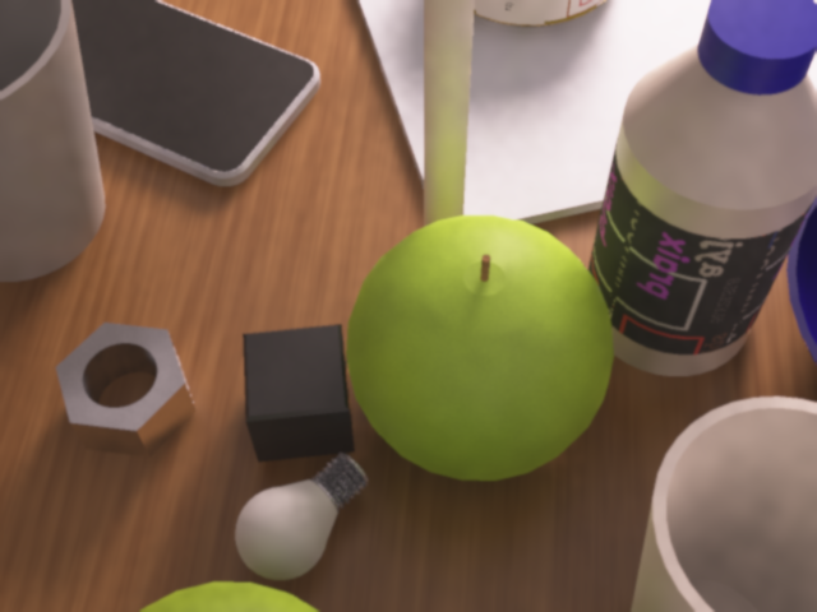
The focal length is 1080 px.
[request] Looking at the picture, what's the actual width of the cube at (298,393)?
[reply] 3.2 centimetres.
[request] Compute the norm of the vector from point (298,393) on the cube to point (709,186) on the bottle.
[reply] 13.9 centimetres.
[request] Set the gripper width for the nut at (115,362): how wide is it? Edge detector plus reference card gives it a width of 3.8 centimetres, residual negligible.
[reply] 3.8 centimetres.
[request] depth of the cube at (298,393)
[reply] 33.9 centimetres.
